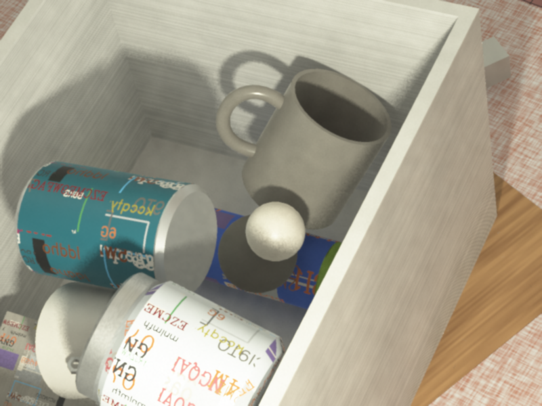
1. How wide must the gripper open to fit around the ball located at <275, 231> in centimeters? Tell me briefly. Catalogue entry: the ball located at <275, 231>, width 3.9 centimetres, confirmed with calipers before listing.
3.9 centimetres wide.
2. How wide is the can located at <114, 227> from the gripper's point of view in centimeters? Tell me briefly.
7.2 centimetres
